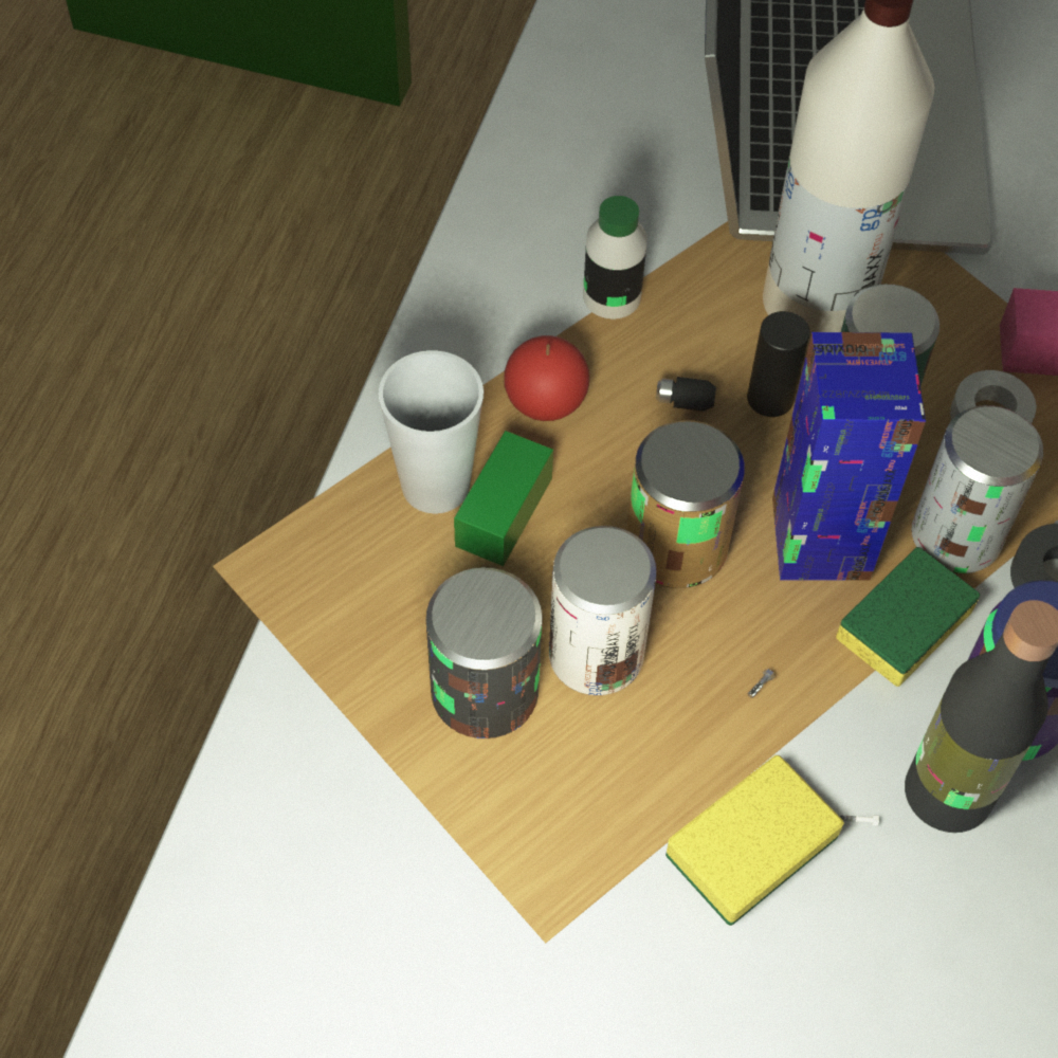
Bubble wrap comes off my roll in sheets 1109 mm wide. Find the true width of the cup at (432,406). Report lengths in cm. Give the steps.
Depth ≈ 122.2 cm
Opposite edges: (390, 442), (479, 420)
Size in pixels = sqrt((479 - 390)^2 + (442 - 420)^2) = 92 px
Focal length ≈ 1790 px
True size = depth * size in pixels / focal length = 122.2 * 92 / 1790 = 6.3 cm
